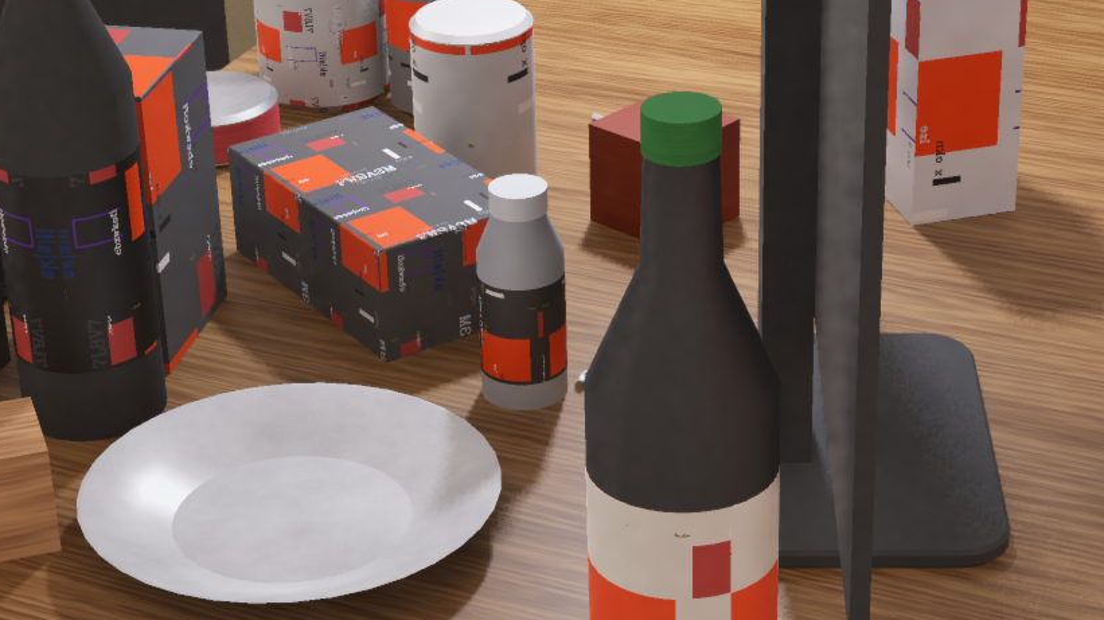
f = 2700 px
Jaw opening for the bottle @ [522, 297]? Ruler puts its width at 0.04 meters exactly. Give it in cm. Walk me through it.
True size = 4.0 cm (from the question)
No estimate is needed, so the answer is 4.0 cm.
